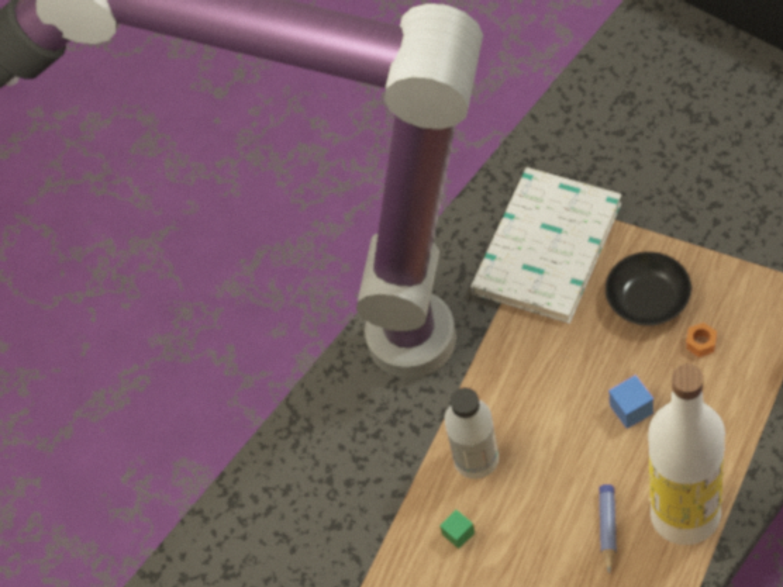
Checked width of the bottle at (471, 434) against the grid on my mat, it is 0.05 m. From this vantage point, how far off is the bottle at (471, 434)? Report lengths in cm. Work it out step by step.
Real span = 5.0 cm (your figure)
Edge pixels: (448, 437), (493, 428)
Span in pixels = √((493 - 448)² + (437 - 428)²) = 46 px
Focal length ≈ 1910 px
Depth = focal length · real span / span in pixels = 1910 · 5.0 / 46 = 207.6 cm
